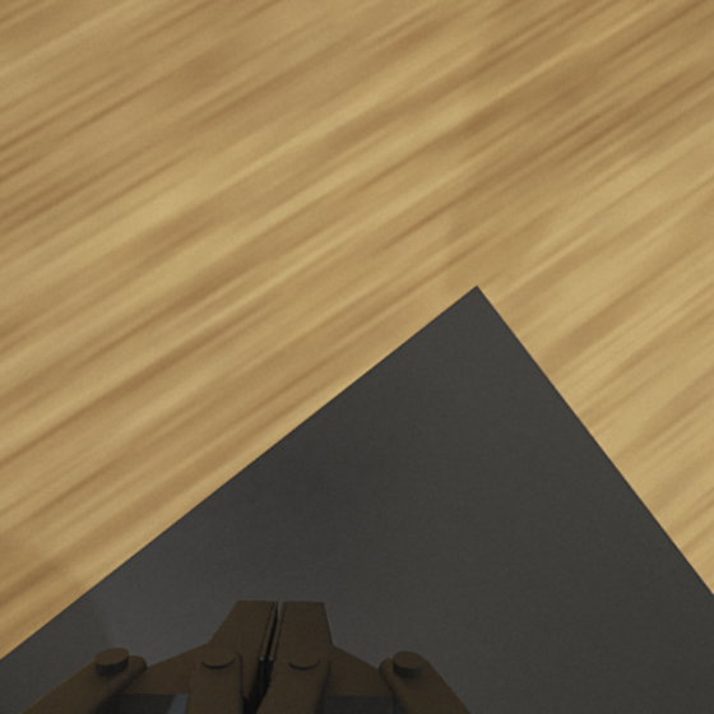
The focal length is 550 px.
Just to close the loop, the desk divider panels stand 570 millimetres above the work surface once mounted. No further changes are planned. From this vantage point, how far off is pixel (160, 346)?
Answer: Pixel (160, 346) sits about 156 millimetres away.
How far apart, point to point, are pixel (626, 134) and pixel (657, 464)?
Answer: The distance is about 104 millimetres.
